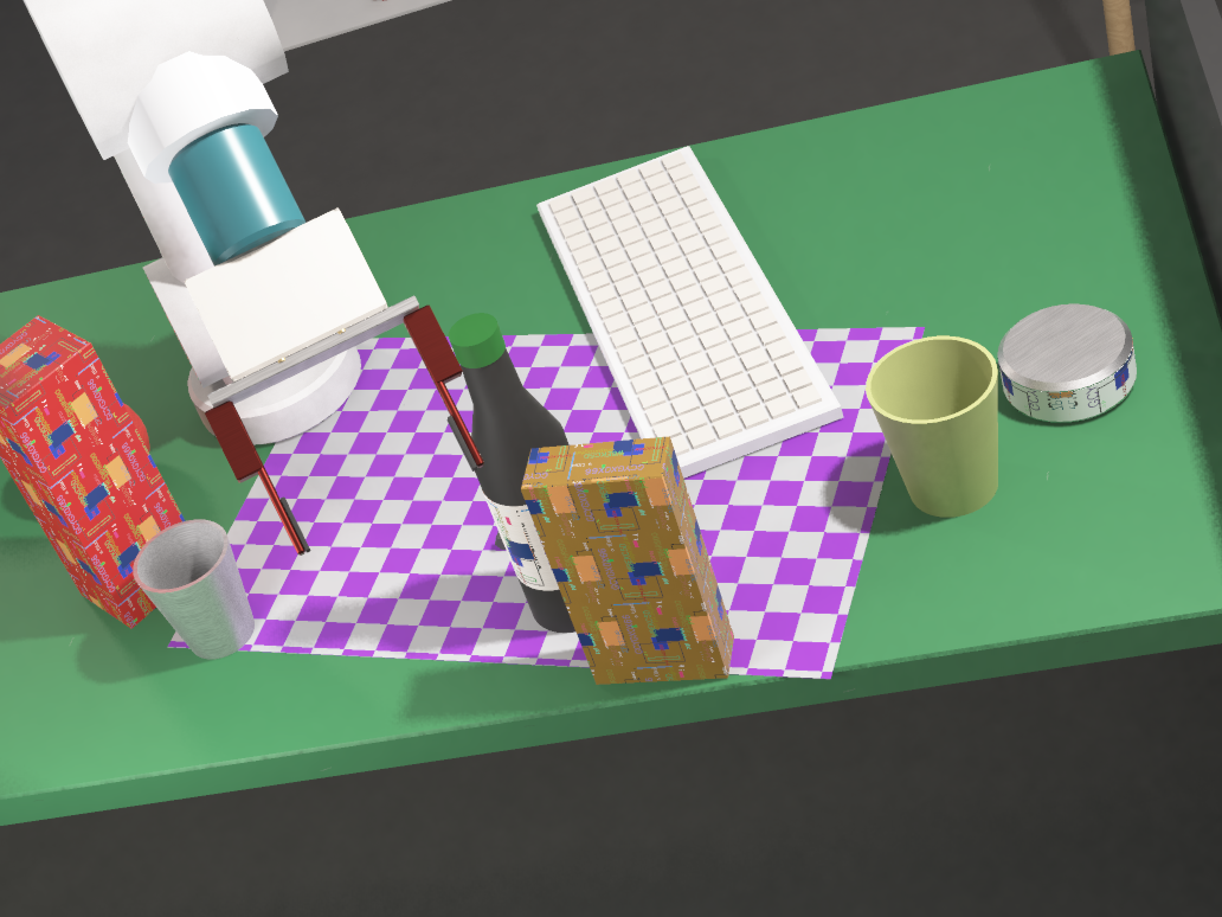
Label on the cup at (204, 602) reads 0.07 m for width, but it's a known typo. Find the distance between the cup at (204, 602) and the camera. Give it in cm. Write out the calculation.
Real span ≈ 5.8 cm
Edges: (156, 605), (240, 577)
Apparent span = √((240 - 156)² + (605 - 577)²) = 89 px
Focal length ≈ 2210 px
Depth = focal length × real span / apparent span = 2210 × 5.8 / 89 = 144.0 cm
